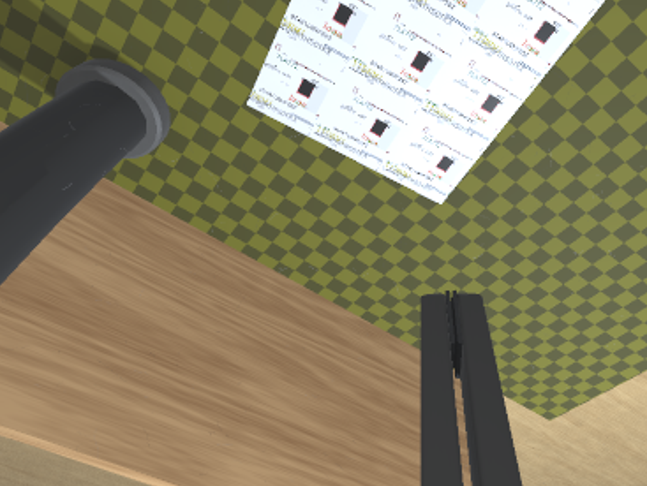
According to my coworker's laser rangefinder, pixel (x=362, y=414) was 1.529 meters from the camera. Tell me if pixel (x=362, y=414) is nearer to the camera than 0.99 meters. No.
